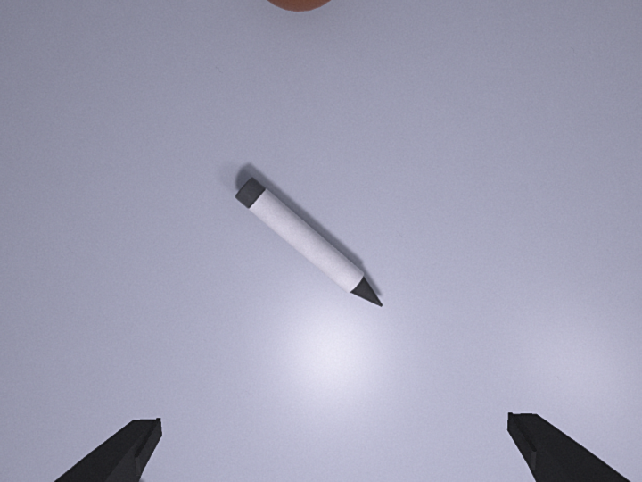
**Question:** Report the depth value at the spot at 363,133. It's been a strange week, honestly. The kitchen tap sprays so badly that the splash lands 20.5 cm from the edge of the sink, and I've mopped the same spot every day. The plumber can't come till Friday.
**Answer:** Estimated at 35.9 cm.

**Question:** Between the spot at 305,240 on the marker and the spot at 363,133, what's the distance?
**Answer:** Approximately 8.1 cm.

